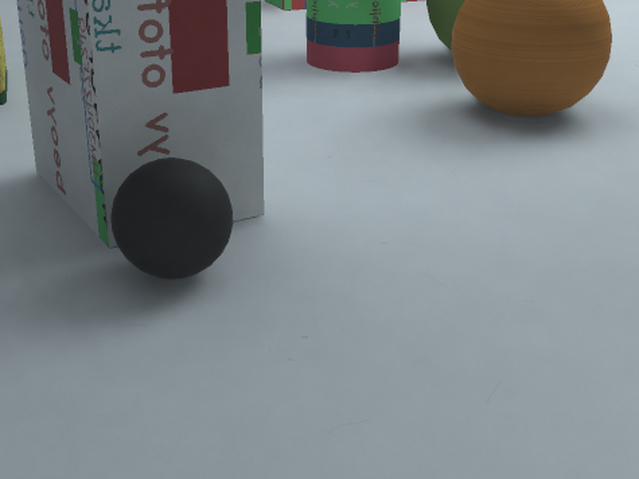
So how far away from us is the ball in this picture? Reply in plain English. 29.6 cm or so.
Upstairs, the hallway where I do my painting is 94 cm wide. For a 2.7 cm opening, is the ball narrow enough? nope
